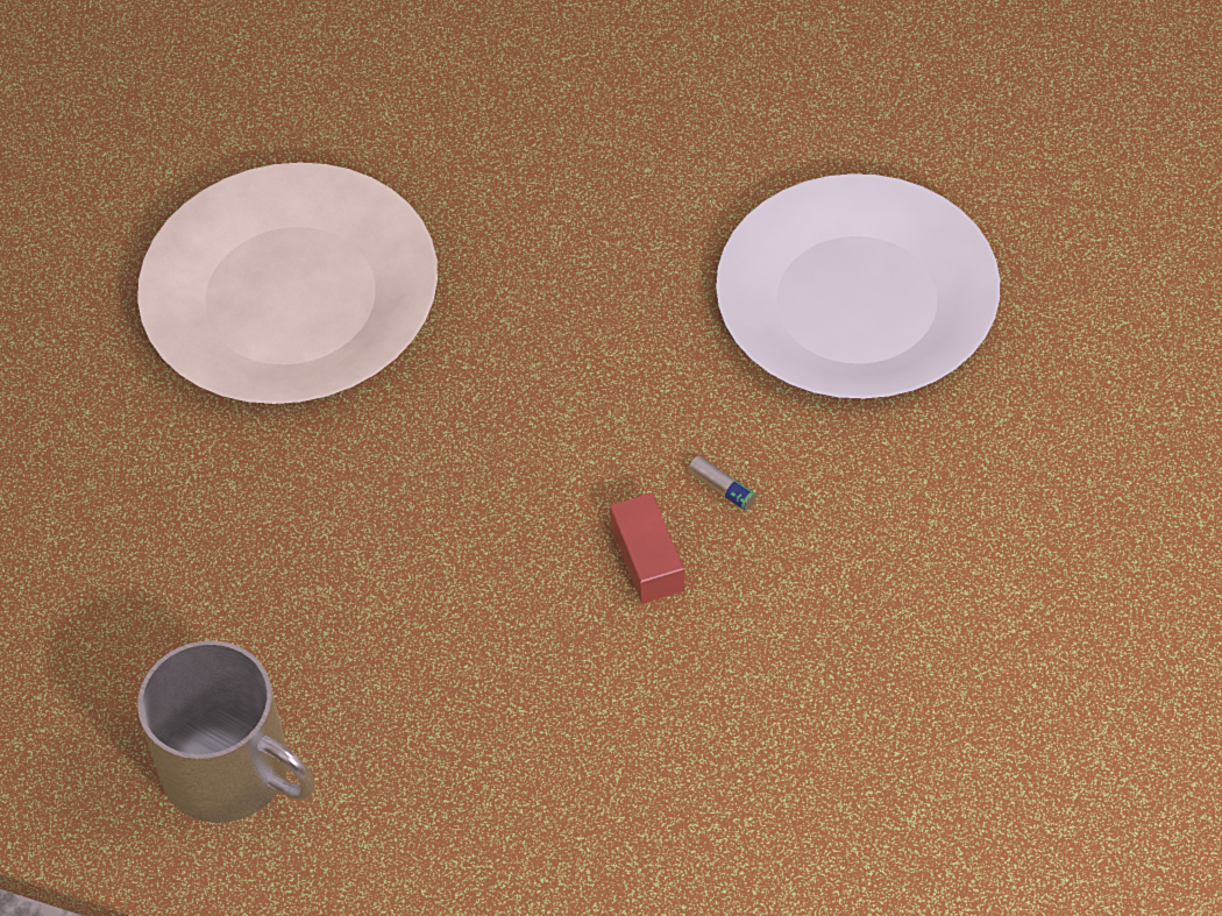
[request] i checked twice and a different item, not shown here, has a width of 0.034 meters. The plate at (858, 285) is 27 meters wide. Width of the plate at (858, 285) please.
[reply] That 27 meters doesn't fit this picture. I'd estimate 0.2 meters.
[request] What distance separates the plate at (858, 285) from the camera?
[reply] 2.23 meters
